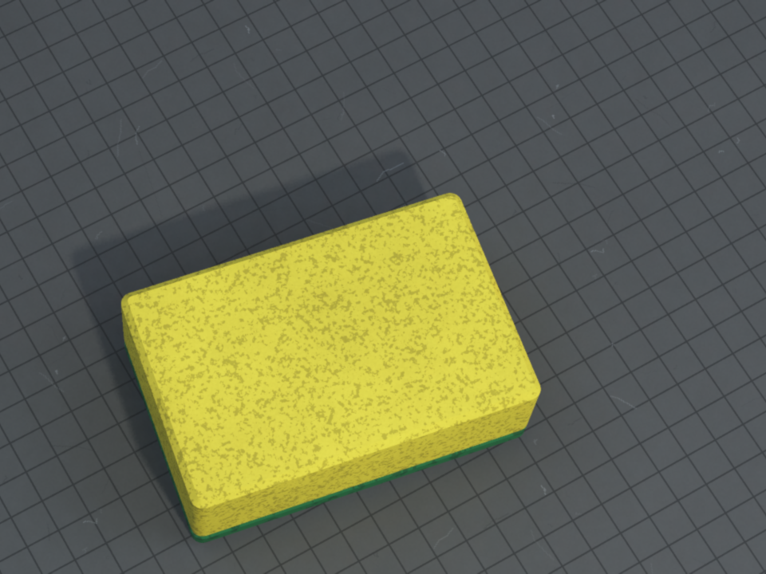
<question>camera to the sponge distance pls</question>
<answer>Around 65.3 centimetres</answer>
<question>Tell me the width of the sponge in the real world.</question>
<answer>Around 7.6 centimetres</answer>
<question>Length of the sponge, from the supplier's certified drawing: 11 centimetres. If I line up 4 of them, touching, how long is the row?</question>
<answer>44 centimetres</answer>
